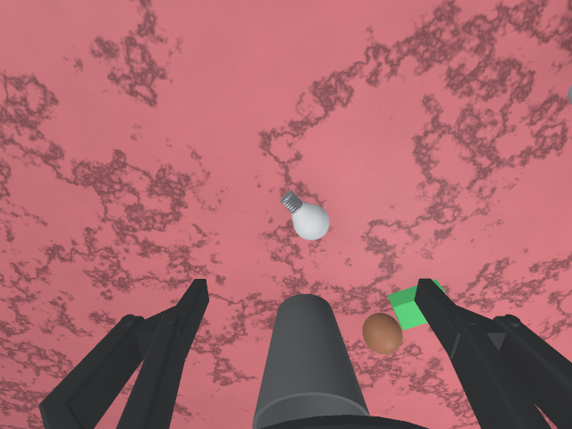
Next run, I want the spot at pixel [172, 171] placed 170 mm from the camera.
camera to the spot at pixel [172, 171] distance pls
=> 230 mm
